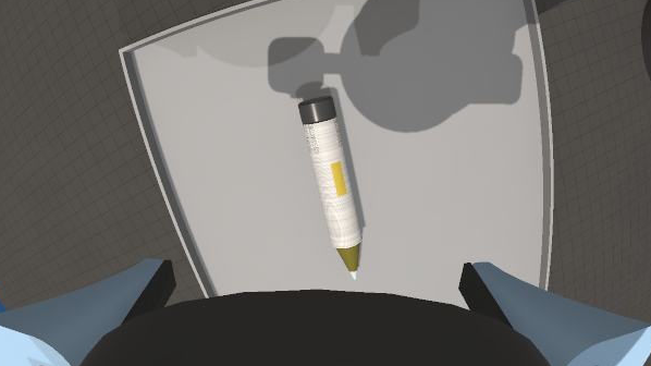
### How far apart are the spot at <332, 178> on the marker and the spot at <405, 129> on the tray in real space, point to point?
5cm.

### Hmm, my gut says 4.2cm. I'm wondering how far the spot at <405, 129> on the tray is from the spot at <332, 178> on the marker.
5cm.

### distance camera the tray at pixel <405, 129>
19.7cm.

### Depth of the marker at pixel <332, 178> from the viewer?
18.7cm.

